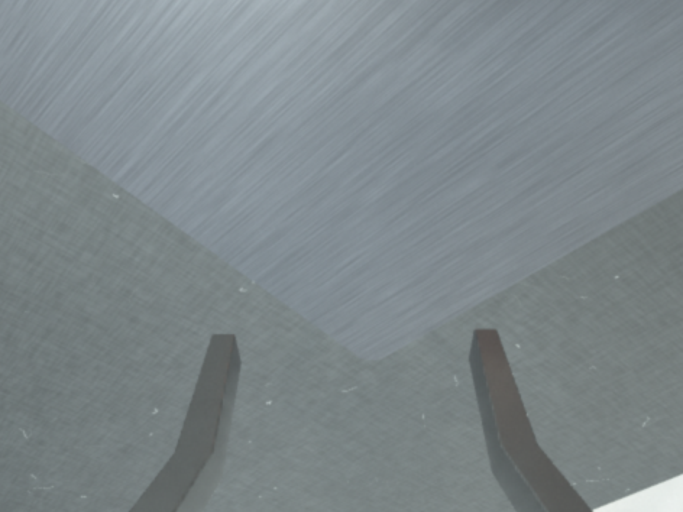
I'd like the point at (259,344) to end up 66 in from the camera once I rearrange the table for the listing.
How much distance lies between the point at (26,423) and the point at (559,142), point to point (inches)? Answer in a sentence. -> Measured in 3D, the distance from the point at (26,423) to the point at (559,142) is 13.9 in.
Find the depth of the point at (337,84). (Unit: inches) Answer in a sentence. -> The camera depth at the point at (337,84) is 8.5 in.
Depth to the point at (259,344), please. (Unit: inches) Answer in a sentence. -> The camera is separated from the point at (259,344) by 12.4 in.
